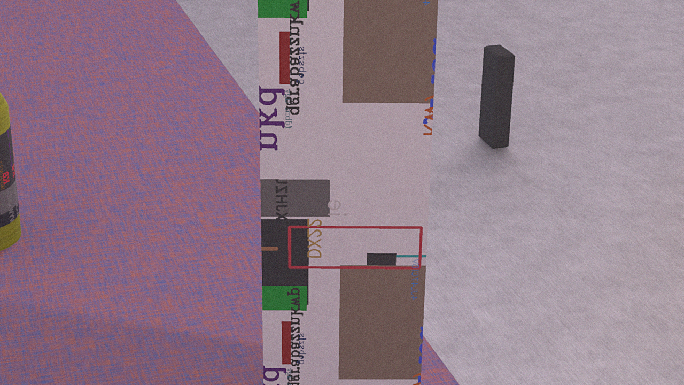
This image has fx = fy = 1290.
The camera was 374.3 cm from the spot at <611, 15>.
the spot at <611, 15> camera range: 374.3 cm
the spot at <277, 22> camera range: 40.1 cm
